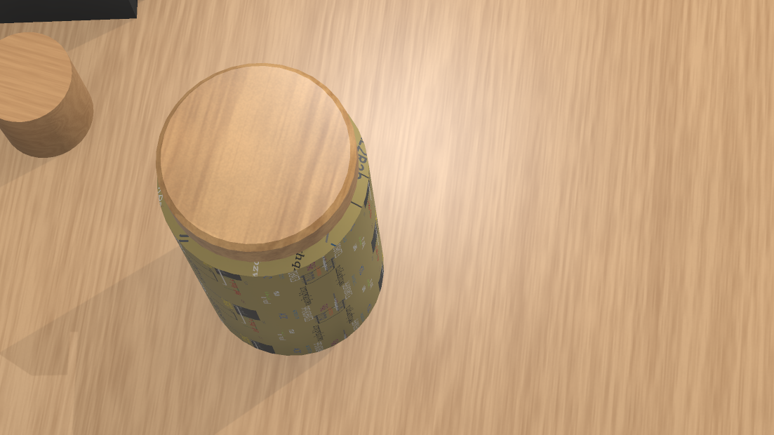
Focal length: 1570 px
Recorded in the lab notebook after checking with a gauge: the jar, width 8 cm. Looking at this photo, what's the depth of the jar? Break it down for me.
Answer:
True size ≈ 8.0 cm, as given
Opposite edges: (168, 226), (372, 194)
Apparent size = √((372 − 168)² + (226 − 194)²) = 206 px
Depth = focal length × true size ÷ apparent size = 1570 × 8.0 ÷ 206 = 61.0 cm
